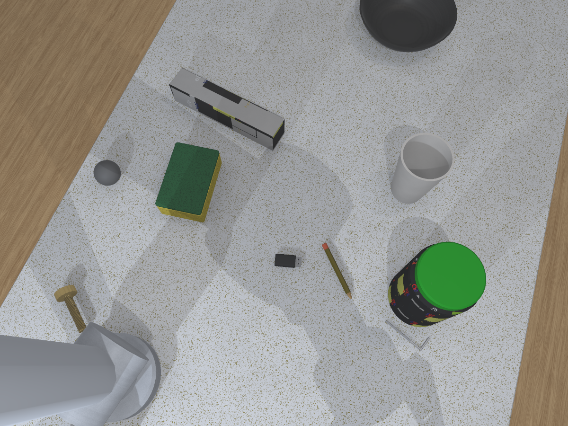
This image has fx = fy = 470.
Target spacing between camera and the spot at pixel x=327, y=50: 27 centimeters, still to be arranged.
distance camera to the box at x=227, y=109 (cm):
74.2
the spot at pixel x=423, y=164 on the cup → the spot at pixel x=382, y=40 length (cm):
23
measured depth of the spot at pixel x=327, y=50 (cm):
83.9
